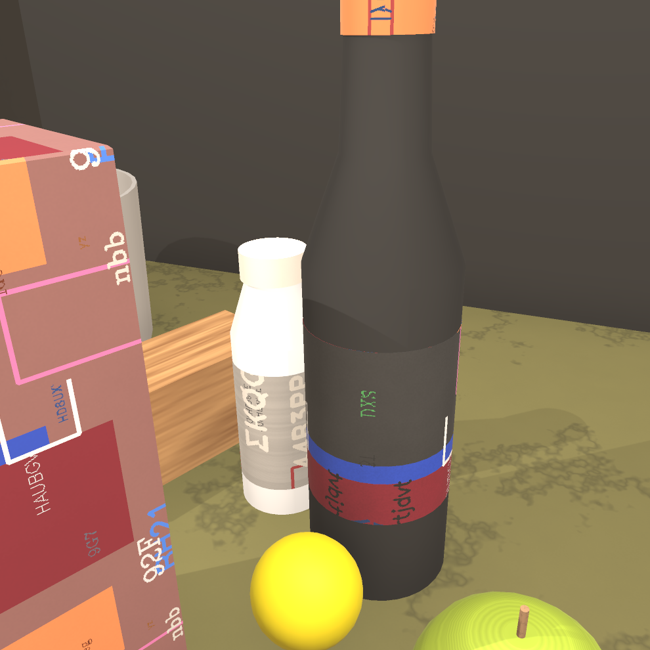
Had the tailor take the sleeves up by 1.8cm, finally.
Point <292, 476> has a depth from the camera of 31.6cm.
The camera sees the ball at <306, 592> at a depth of 23.4cm.
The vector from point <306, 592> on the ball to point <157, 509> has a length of 6.8cm.
